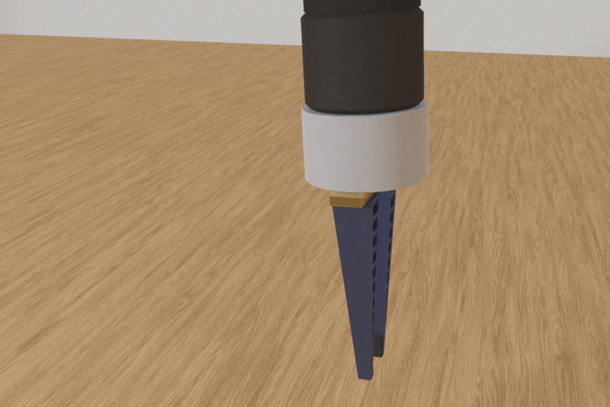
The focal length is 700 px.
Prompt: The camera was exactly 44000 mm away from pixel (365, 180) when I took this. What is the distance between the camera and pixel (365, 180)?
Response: I think there's been a mix-up: it looks like 375 mm, not 44000 mm.

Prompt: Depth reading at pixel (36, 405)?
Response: around 845 mm

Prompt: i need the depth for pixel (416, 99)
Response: around 377 mm

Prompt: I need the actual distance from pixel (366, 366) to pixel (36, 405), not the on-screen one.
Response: around 570 mm

